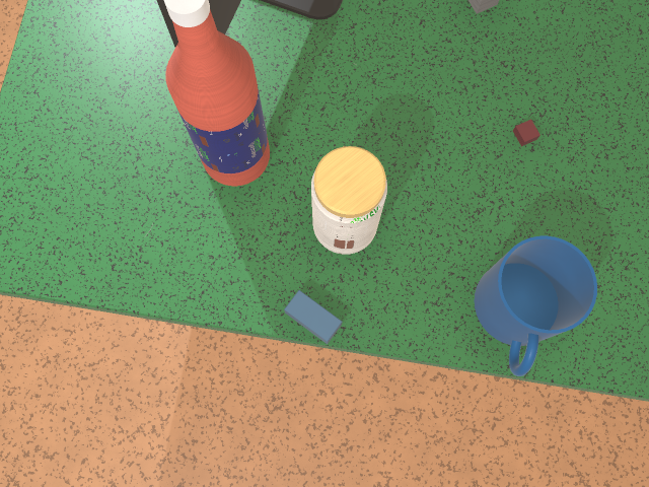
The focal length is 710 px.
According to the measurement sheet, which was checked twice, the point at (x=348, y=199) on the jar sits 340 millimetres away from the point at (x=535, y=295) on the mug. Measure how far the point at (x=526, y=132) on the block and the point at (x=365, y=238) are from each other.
Straight line: 303 millimetres.
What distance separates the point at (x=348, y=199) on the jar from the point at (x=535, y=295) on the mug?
Straight line: 340 millimetres.
